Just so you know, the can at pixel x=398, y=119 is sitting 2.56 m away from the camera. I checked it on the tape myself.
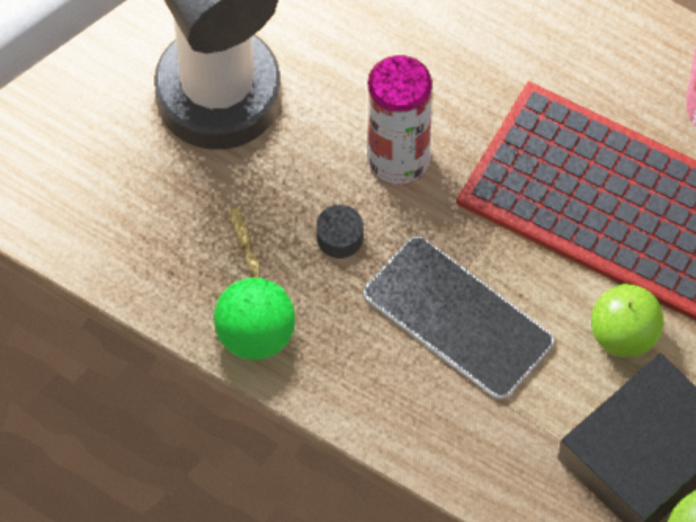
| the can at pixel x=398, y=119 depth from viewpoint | 2.56 m |
